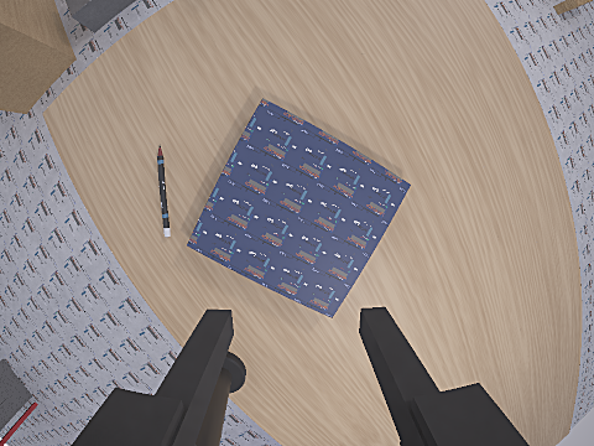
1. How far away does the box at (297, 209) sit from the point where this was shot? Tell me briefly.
The box at (297, 209) is at a depth of 15.4 inches.
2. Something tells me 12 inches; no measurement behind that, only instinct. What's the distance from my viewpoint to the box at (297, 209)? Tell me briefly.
The box at (297, 209) sits 15.4 inches from the camera.
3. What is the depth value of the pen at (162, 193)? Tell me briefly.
The distance from the camera to the pen at (162, 193) is 15.6 inches.
